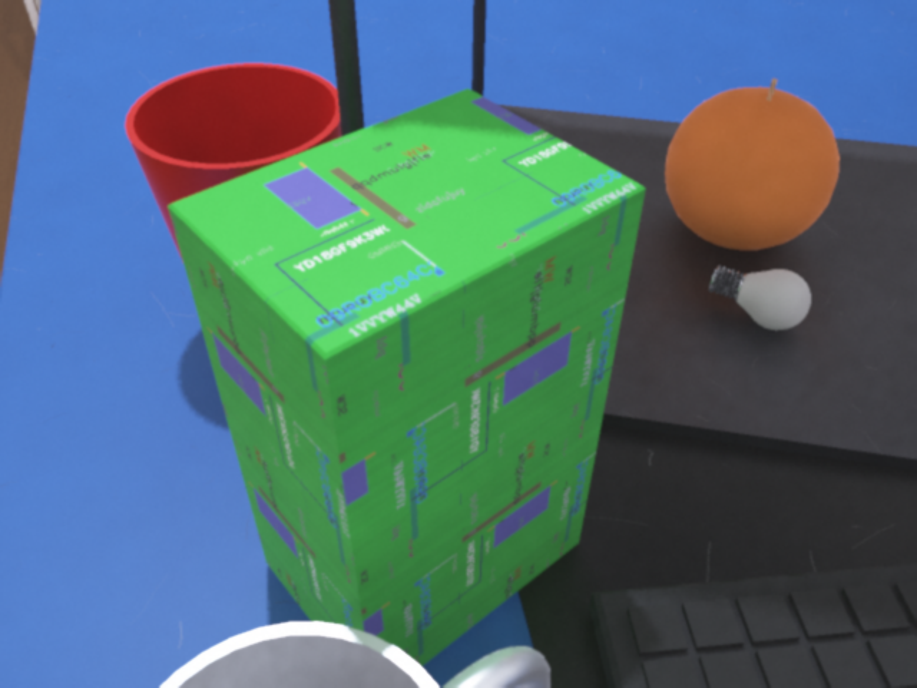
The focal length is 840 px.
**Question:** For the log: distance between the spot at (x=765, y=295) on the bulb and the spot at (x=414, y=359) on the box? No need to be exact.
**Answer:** Just about 25 cm.

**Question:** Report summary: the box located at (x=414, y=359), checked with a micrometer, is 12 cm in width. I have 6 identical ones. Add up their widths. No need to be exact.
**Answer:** It works out to 72 cm.

